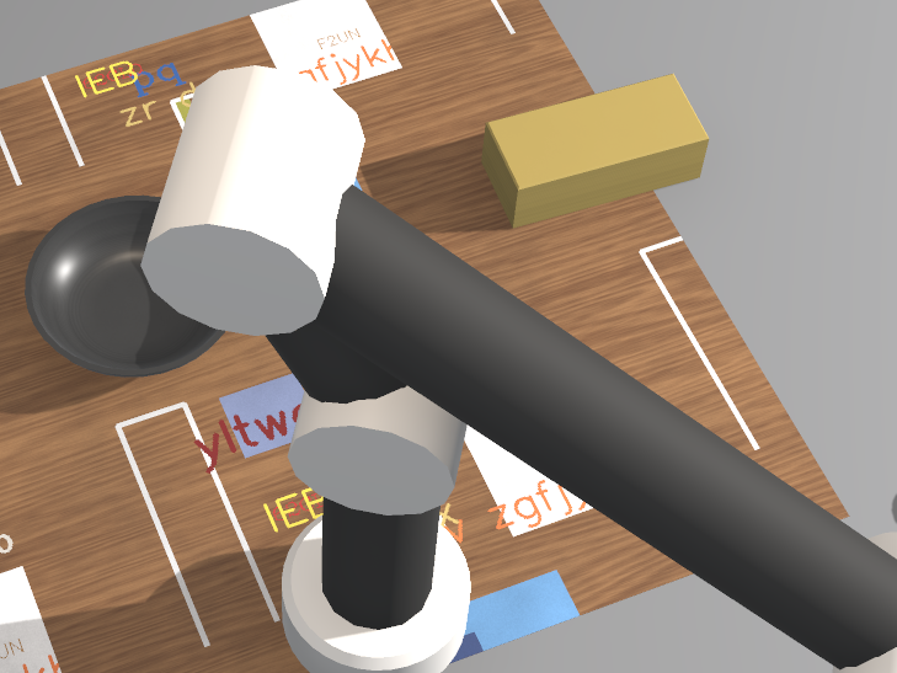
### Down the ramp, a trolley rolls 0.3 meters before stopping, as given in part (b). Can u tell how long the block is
0.106 meters

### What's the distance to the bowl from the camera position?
1.089 meters

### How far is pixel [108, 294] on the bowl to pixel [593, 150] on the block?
0.245 meters

